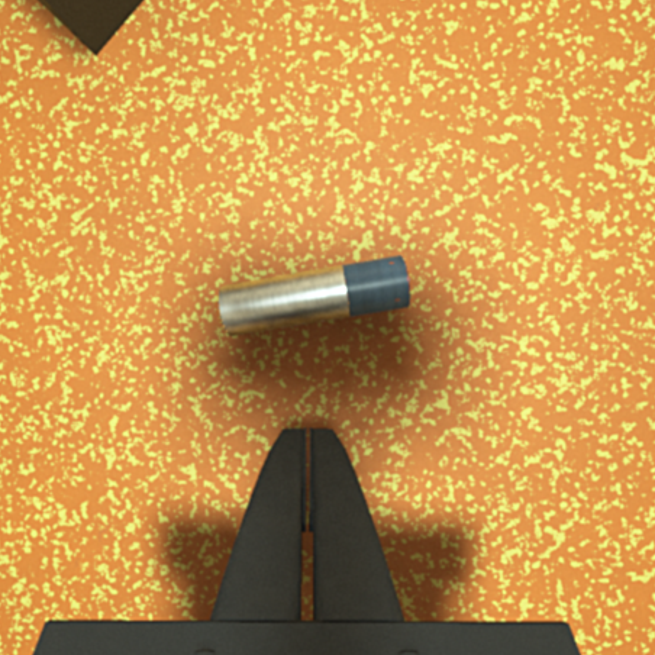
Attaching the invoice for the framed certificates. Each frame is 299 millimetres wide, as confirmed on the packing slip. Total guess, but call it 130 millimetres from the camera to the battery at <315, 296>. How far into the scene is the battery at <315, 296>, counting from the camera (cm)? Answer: 11.1 cm
